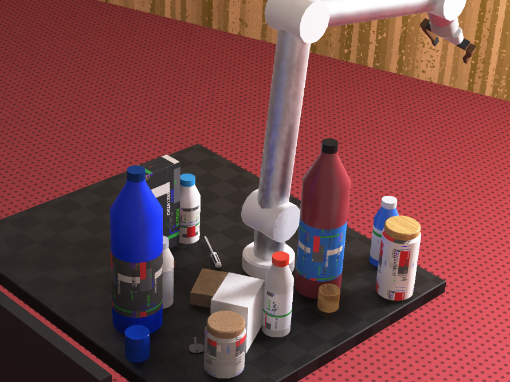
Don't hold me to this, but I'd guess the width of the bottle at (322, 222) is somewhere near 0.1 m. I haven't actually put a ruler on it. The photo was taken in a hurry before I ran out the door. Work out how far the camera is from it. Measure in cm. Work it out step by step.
Physical span ≈ 8.6 cm
Endpoints: (300, 216), (347, 220)
Apparent span = √((347 - 300)² + (220 - 216)²) = 47 px
Focal length ≈ 1180 px
Distance = focal length × physical span / apparent span = 1180 × 8.6 / 47 = 215.9 cm
